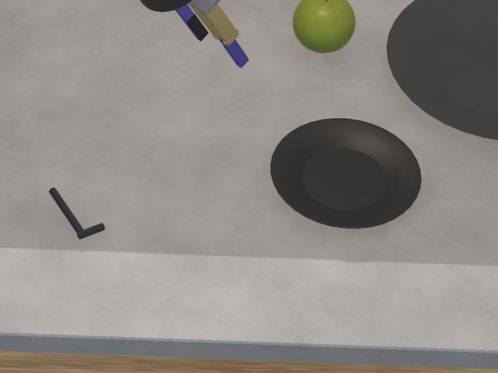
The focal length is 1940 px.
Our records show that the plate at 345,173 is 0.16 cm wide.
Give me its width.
Roughly 0.16m. The 0.16 cm figure must have the wrong number or unit.
